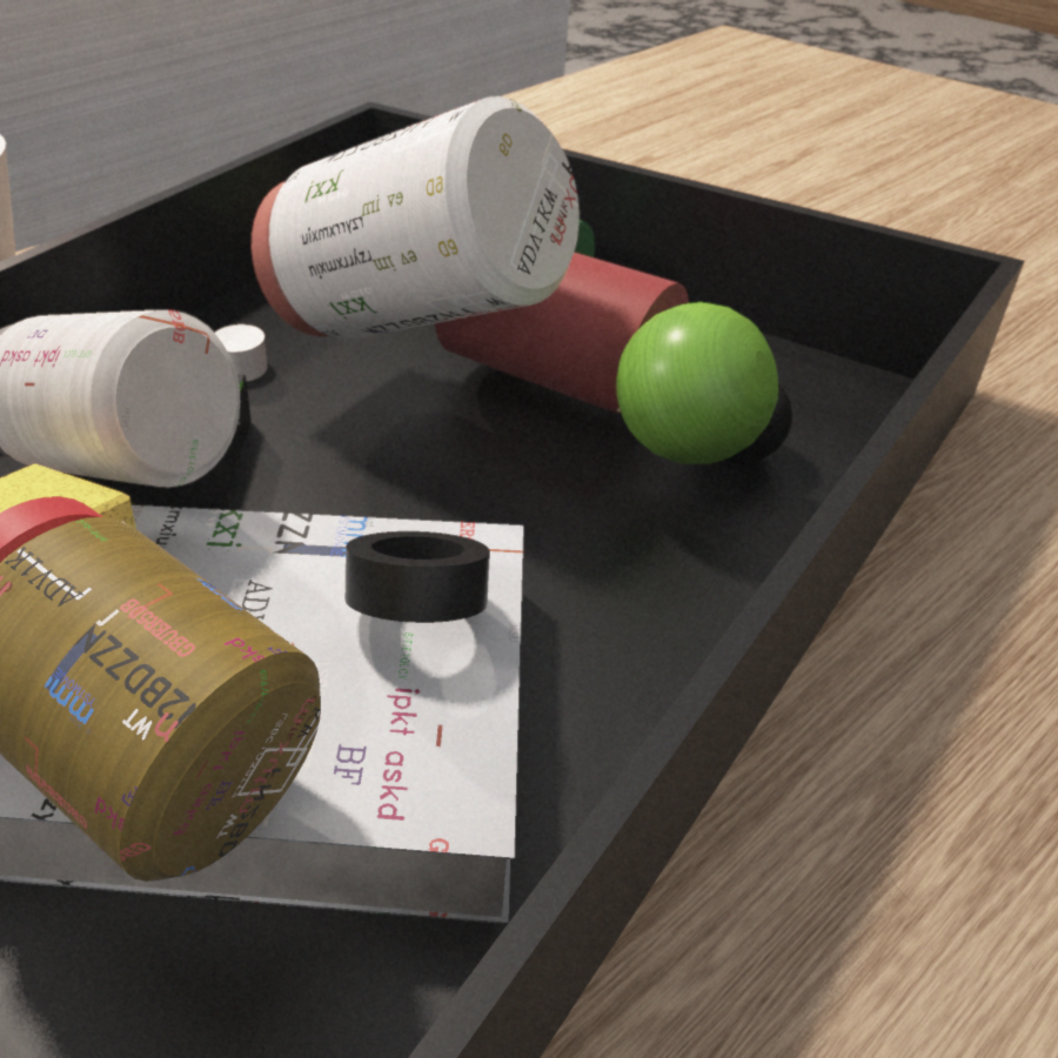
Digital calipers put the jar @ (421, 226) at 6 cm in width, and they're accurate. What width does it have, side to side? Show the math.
Physical span ≈ 6.0 cm (given)
Answer: 6.0 cm
